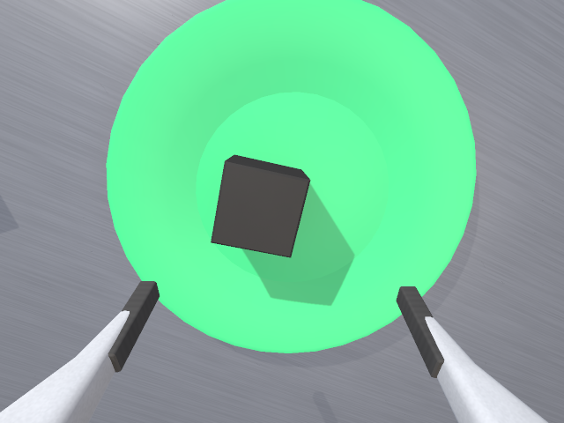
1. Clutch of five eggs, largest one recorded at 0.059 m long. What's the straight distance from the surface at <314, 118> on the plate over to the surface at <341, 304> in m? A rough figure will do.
0.14 m
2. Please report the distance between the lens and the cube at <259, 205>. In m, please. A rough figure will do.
0.16 m
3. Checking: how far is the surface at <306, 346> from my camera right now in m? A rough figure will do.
0.22 m
